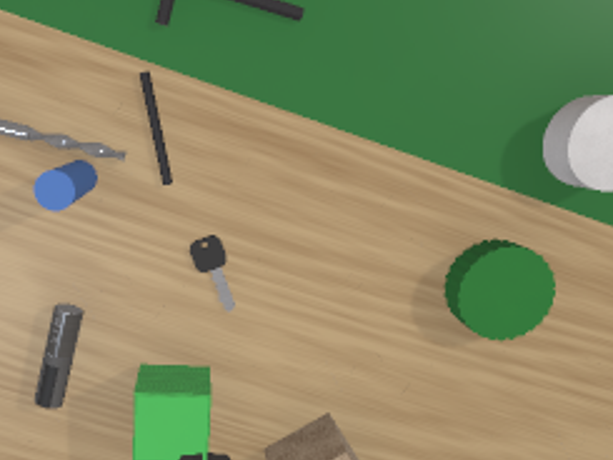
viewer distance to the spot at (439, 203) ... 397 mm.
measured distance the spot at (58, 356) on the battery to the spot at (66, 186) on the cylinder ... 123 mm.
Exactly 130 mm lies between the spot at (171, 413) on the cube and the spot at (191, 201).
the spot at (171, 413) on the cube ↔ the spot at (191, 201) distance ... 130 mm.
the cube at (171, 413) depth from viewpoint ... 351 mm.
